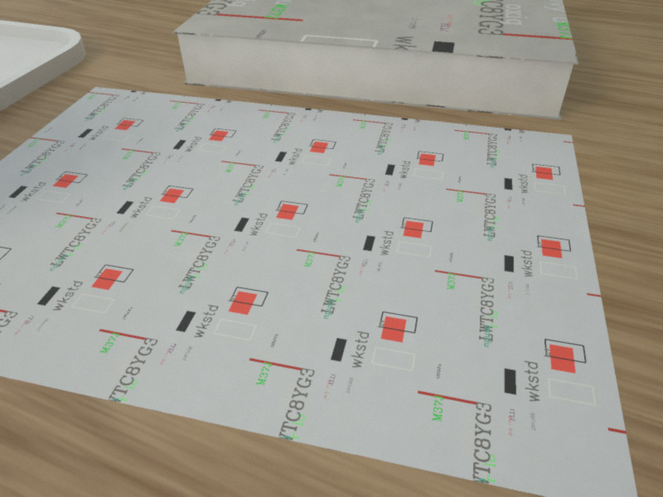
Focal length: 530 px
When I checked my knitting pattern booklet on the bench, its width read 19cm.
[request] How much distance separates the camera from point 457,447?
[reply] 16.1cm
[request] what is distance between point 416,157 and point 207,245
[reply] 12cm
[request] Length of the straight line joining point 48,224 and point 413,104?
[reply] 21.1cm
